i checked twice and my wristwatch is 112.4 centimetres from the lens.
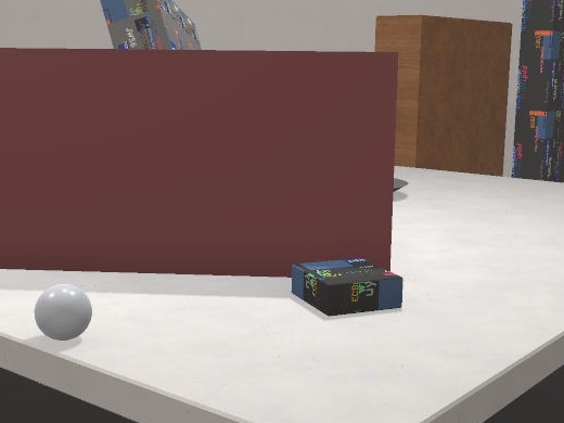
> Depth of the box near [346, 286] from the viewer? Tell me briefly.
Roughly 72 centimetres.
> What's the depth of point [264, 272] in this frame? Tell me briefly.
About 84.7 centimetres from the camera.
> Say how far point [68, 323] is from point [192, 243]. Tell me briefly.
Somewhere around 23.2 centimetres.
